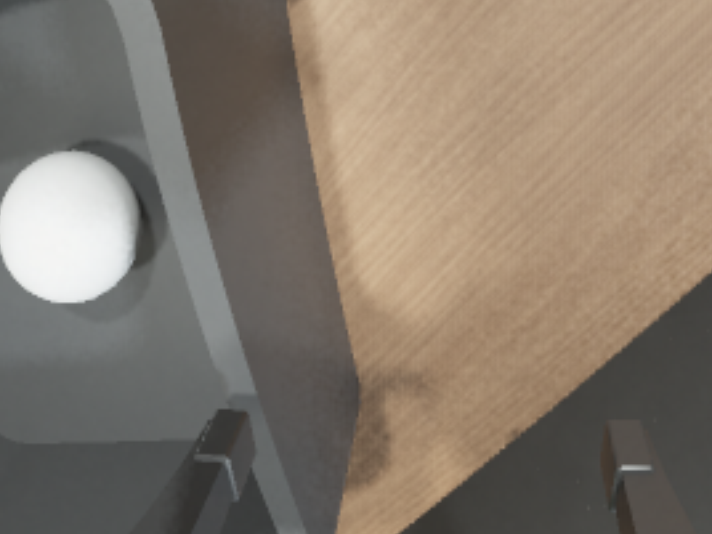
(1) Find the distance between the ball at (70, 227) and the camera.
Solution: Around 179 millimeters.
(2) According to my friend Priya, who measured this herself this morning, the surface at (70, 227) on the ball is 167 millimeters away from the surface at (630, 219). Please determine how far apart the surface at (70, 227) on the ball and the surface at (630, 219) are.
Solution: 167 millimeters.
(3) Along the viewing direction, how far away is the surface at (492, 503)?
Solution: Around 944 millimeters.
